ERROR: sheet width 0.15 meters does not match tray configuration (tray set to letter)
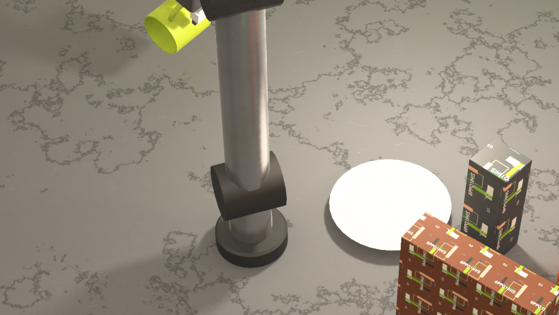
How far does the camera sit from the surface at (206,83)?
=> 2.19 meters
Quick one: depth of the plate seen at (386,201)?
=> 1.98 meters
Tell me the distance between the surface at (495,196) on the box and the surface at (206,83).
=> 0.65 meters
